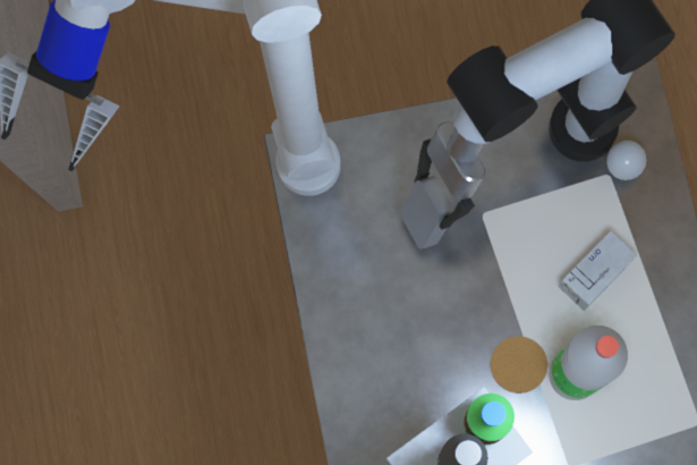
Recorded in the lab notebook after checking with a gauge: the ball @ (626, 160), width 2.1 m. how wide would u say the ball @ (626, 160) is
Roughly 0.06 m. The 2.1 m figure must have the wrong number or unit.
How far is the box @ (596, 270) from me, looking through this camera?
1.83 m
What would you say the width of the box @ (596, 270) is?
0.06 m
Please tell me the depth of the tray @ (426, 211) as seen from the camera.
1.79 m
